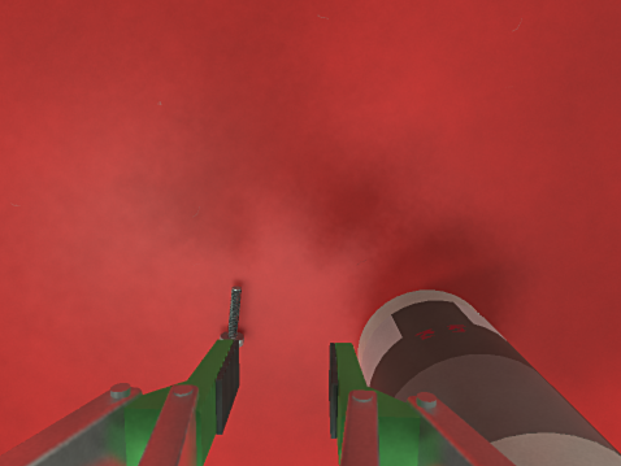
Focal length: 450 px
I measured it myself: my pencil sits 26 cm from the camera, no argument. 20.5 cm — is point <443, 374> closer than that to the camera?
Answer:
yes
